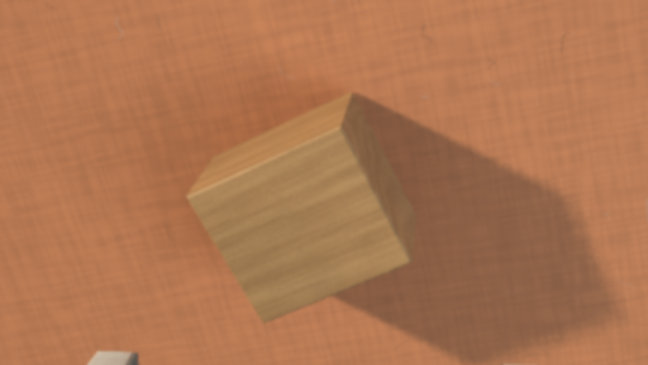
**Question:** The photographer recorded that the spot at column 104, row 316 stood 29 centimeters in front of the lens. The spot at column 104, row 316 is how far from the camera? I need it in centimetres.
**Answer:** 29 cm

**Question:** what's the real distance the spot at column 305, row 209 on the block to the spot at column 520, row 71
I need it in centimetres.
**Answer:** 7.1 cm

